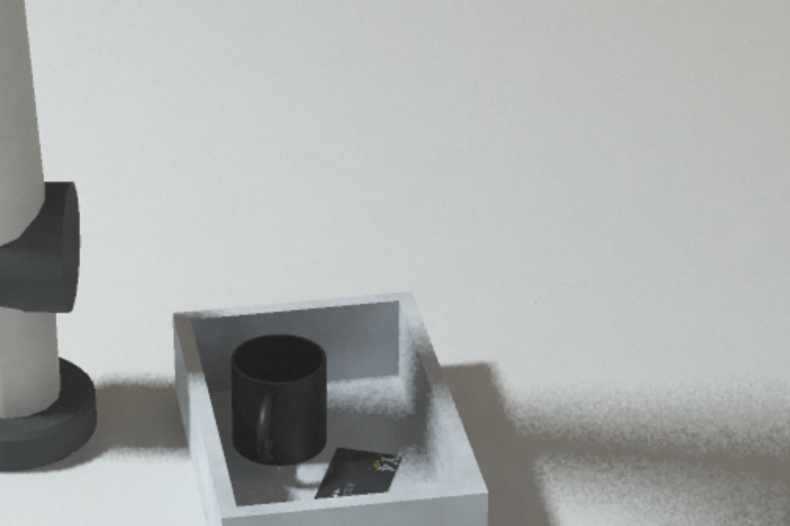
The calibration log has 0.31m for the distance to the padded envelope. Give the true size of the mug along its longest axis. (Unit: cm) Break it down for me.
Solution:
Depth ≈ 231.3 cm
Endpoints: (278, 334), (278, 465)
Apparent size = 465 − 334 = 131 px
Focal length ≈ 2870 px
Physical size = depth × apparent size ÷ focal length = 231.3 × 131 ÷ 2870 = 10.6 cm
